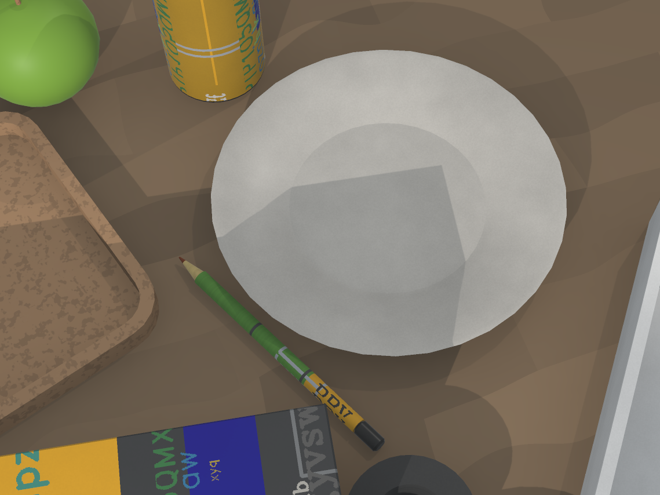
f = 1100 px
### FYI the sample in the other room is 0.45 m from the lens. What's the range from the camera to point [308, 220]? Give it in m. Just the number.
0.56

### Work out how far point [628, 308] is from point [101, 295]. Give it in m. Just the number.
0.26

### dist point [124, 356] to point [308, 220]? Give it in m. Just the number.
0.11

